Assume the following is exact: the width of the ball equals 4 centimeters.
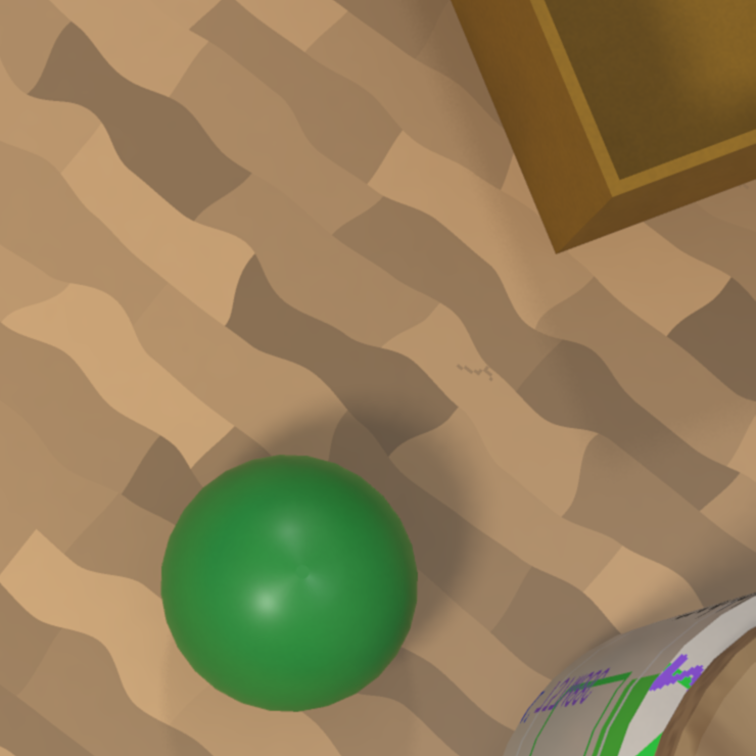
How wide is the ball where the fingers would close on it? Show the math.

Physical span ≈ 4.0 cm (given)
No estimate is needed, so the answer is 4.0 cm.
